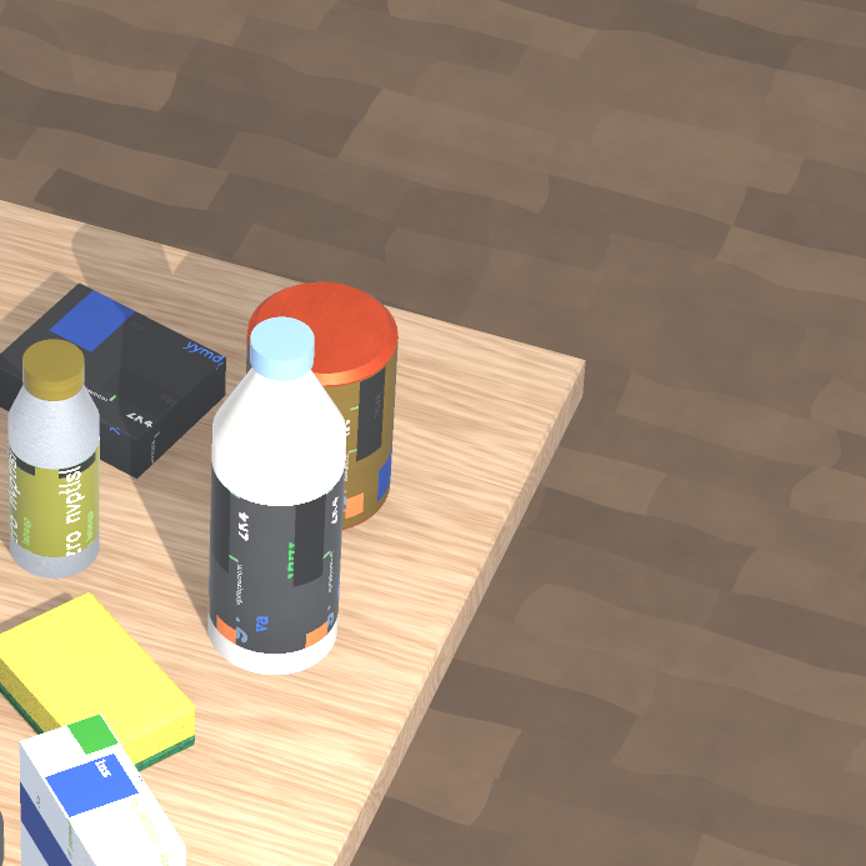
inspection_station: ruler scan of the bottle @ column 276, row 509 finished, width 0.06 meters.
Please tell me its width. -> 0.06 meters.
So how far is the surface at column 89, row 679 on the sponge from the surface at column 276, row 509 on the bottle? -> 0.12 meters.
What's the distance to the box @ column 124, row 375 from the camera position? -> 2.61 meters.
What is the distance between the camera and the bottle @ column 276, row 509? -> 2.42 meters.
